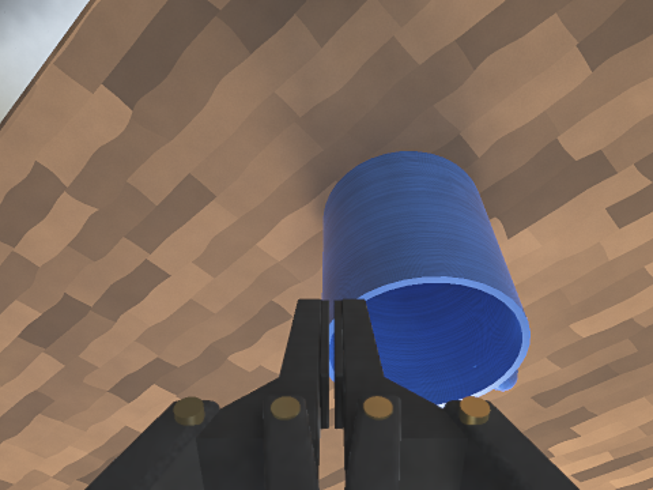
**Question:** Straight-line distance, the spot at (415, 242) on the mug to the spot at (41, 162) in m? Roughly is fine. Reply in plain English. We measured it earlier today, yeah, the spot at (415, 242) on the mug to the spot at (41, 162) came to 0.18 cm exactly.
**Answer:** Roughly 0.18 meters. The 0.18 cm figure must have the wrong number or unit.

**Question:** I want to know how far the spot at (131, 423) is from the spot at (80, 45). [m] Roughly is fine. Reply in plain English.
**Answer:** My estimate is 0.29 meters.

